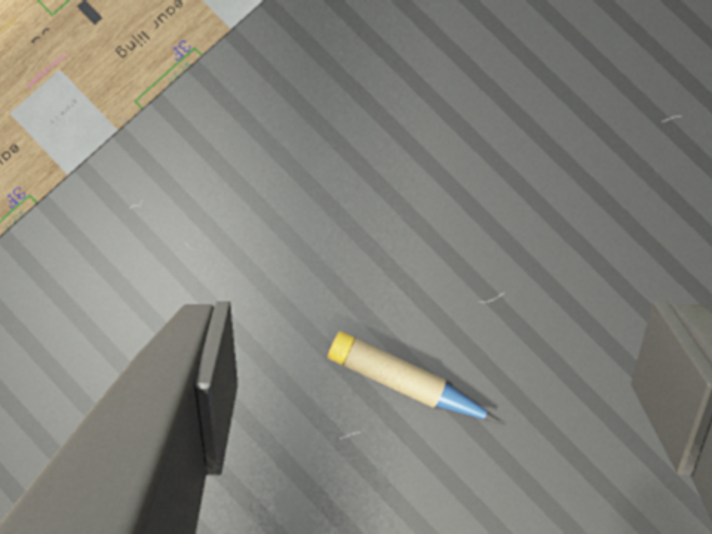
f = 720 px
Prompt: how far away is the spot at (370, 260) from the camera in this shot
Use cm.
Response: 42.1cm

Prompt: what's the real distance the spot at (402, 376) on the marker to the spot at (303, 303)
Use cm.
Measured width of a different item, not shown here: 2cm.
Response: 7.1cm

